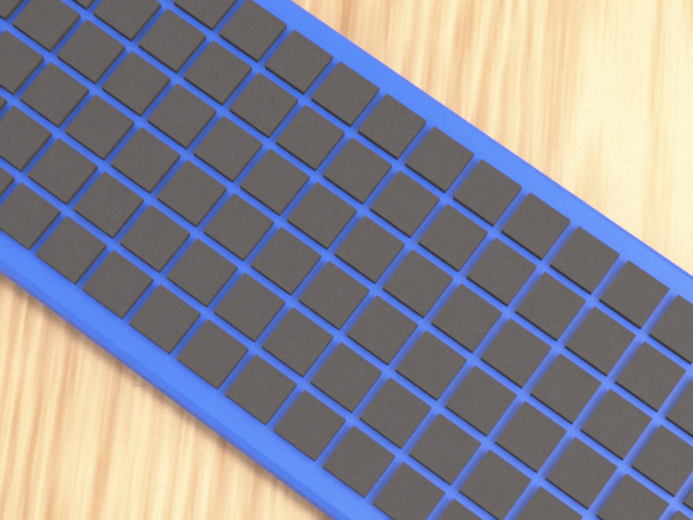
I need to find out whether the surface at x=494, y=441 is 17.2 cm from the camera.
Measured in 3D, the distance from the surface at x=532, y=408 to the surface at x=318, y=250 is 8.5 cm.
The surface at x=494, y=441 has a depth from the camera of 57.6 cm.
